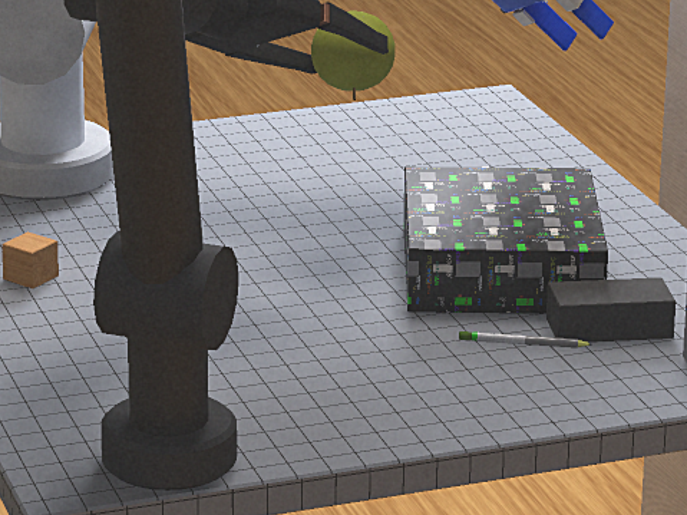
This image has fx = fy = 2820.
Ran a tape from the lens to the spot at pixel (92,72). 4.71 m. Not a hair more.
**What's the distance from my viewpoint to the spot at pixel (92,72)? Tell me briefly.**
4.71 m, as you mentioned.

